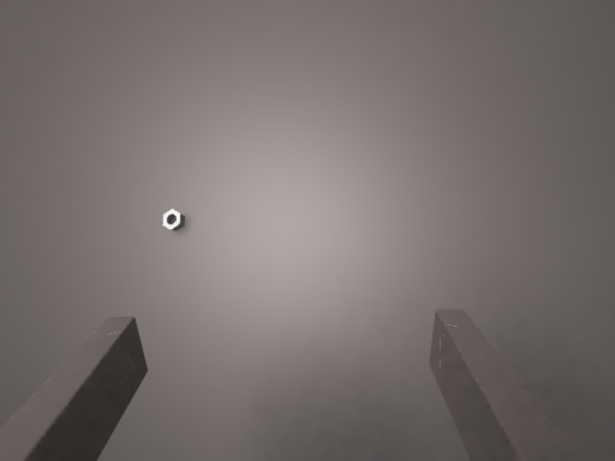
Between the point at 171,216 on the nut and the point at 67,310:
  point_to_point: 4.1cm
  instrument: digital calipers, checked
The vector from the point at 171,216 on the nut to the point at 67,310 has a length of 4.1cm.
